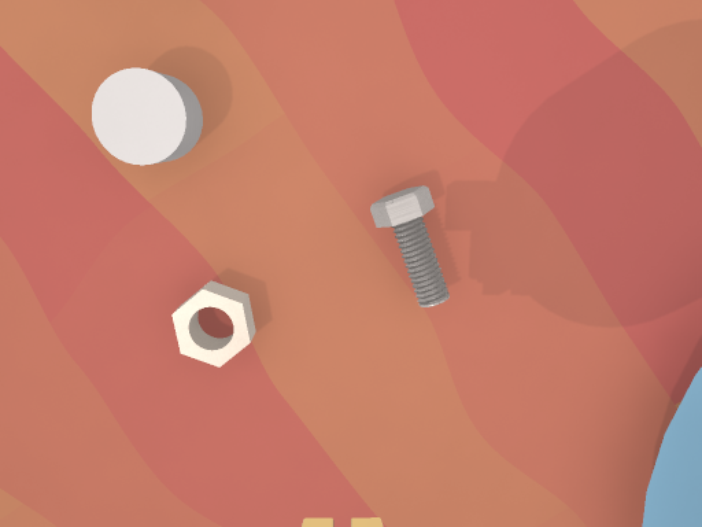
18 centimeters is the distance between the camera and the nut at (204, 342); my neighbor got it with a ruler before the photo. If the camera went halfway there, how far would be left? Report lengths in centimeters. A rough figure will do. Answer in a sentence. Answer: It works out to 9 centimeters.
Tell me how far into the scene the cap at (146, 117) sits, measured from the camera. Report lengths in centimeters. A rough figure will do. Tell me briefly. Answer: Depth: 16 centimeters.
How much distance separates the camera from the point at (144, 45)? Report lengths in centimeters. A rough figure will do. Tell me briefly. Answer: 17 centimeters from the camera.
